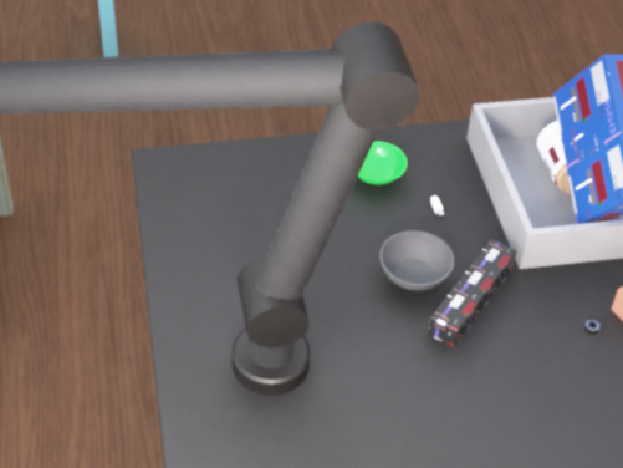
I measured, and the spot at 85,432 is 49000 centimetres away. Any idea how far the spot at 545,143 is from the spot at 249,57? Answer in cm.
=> 75 centimetres
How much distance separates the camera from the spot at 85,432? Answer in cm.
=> About 266 centimetres, going by the photo. Is 49000 centimetres a typo?
